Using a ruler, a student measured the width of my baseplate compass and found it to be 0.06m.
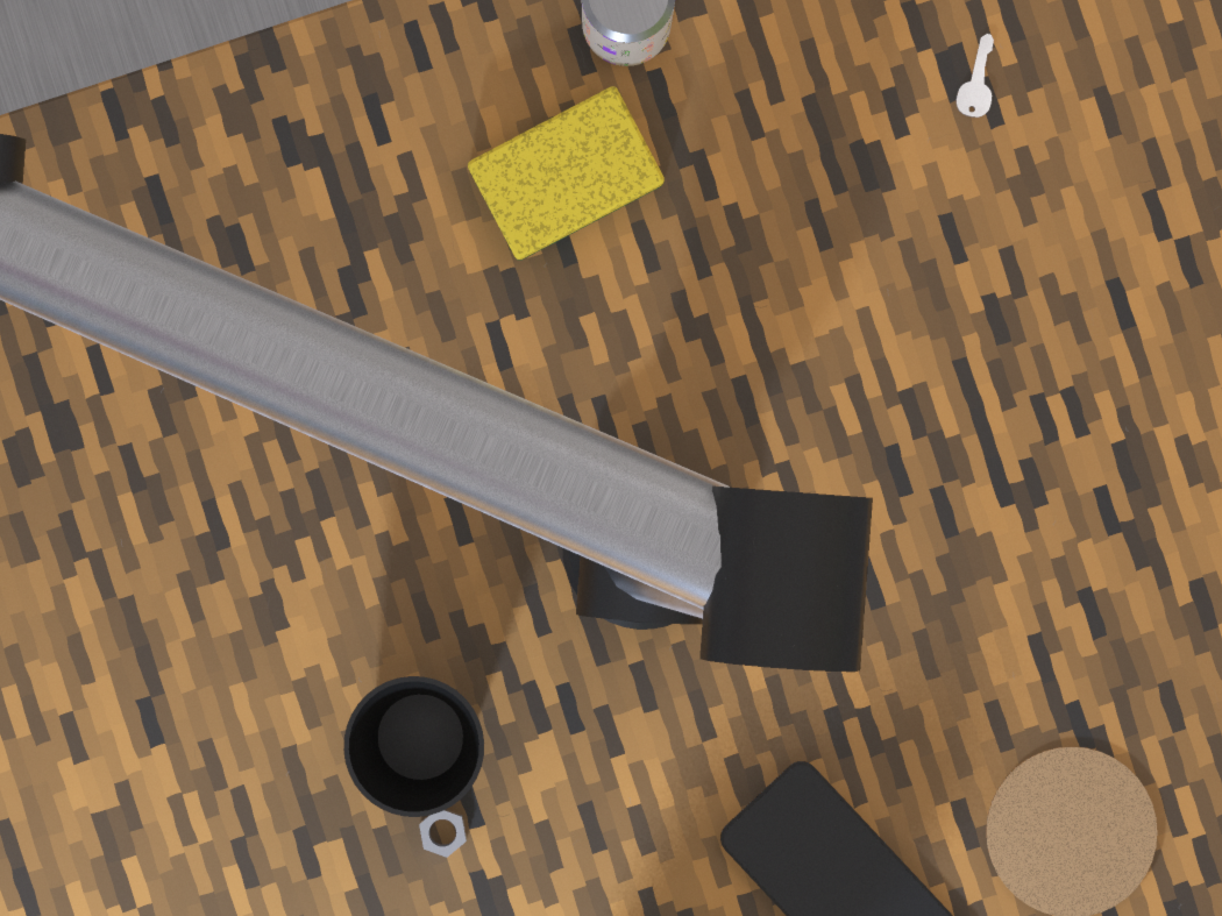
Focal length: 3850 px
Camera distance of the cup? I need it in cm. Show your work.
Real span ≈ 8.2 cm
Edges: (343, 746), (483, 746)
Span in the image = 483 − 343 = 140 px
Distance = focal length × real span / span in the image = 3850 × 8.2 / 140 = 225.5 cm
